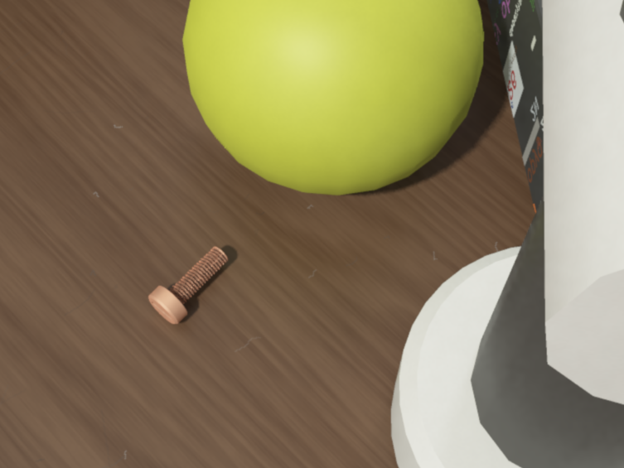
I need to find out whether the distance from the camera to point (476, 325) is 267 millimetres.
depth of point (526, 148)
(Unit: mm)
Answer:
300
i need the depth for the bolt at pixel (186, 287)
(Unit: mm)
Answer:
277
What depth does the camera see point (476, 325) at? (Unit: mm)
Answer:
243
